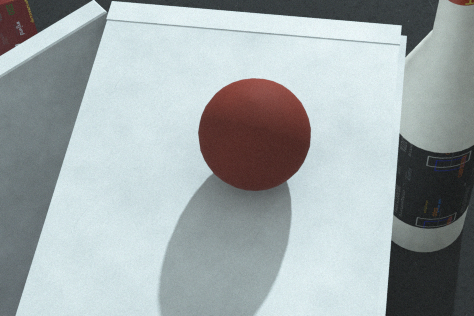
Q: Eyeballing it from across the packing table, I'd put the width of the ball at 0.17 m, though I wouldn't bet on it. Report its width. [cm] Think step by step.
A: Distance: about 49.0 cm
Endpoints: (199, 141), (310, 127)
Apparent span = sqrt((310 - 199)^2 + (141 - 127)^2) = 112 px
Focal length: about 1000 px
Physical span = distance * apparent span / focal length = 49.0 * 112 / 1000 = 5.5 cm
